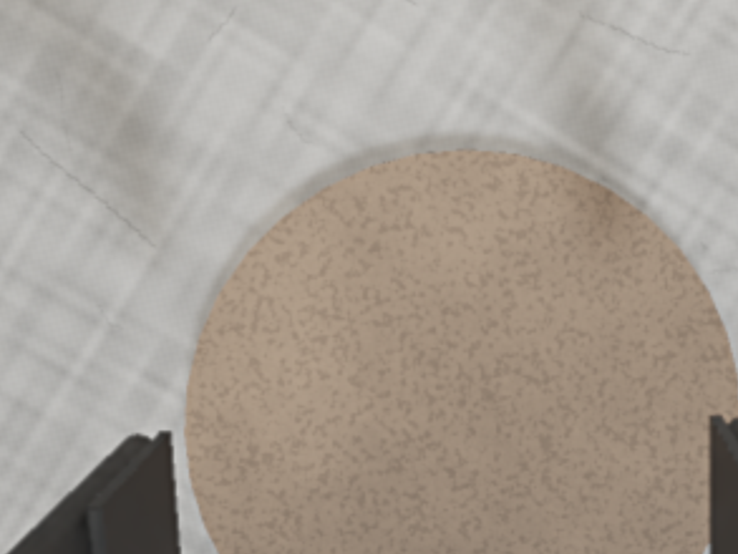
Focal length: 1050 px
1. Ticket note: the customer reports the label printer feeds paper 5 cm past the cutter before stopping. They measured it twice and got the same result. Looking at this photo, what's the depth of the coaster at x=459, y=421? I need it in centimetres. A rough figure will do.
19 cm
